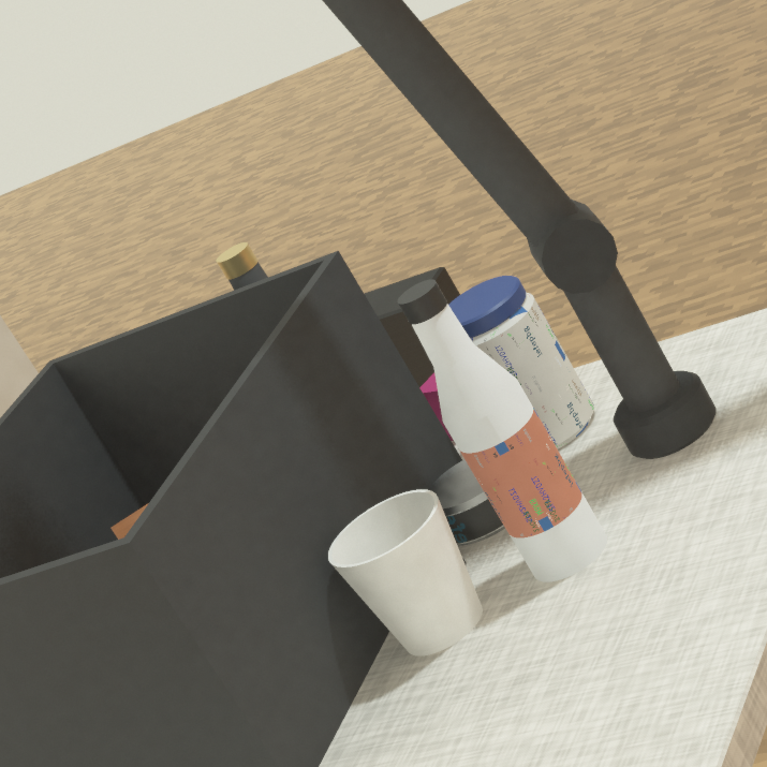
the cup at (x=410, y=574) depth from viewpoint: 1.61 metres
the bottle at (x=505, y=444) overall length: 0.24 metres
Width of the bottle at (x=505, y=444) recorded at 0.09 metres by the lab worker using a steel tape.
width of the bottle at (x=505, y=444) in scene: 0.09 metres
